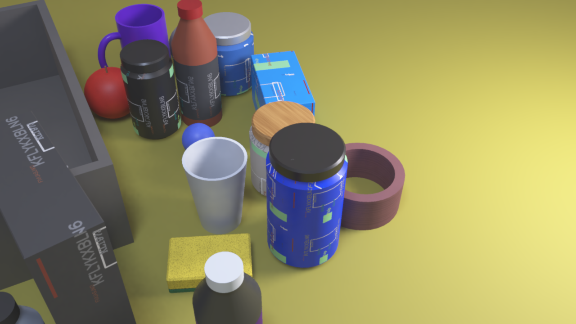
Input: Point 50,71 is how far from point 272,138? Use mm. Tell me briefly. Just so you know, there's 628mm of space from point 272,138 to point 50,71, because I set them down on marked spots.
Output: Using the given value, 628mm.
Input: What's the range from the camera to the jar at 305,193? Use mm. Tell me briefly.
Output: The camera is 686mm from the jar at 305,193.
